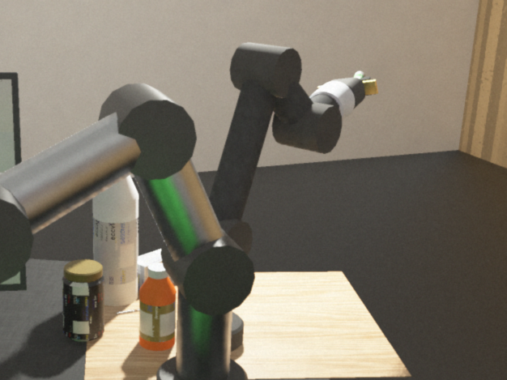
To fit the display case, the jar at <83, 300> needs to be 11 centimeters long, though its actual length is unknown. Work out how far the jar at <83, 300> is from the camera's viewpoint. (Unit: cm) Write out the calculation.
Physical size ~ 12.5 cm
Endpoints: (83, 259), (83, 341)
Size in the image = 341 - 259 = 82 px
Focal length ~ 790 px
Depth = focal length * physical size / size in the image = 790 * 12.5 / 82 = 120.4 cm
